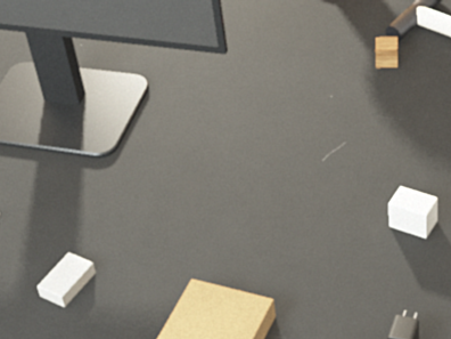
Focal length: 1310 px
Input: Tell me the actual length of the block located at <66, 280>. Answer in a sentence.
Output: The overall length of the block located at <66, 280> works out to 0.07m.
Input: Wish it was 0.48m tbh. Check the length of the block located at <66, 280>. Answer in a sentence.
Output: The longest visible dimension of the block located at <66, 280> is 0.07m.
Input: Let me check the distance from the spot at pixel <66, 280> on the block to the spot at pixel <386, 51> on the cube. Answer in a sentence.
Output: Measured point to point, the spot at pixel <66, 280> on the block and the spot at pixel <386, 51> on the cube are 0.56m apart.
